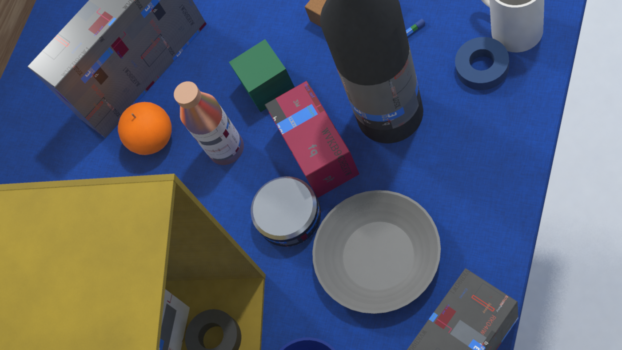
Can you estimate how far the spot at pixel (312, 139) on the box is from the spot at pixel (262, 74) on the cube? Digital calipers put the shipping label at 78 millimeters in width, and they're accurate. roughly 130 millimeters
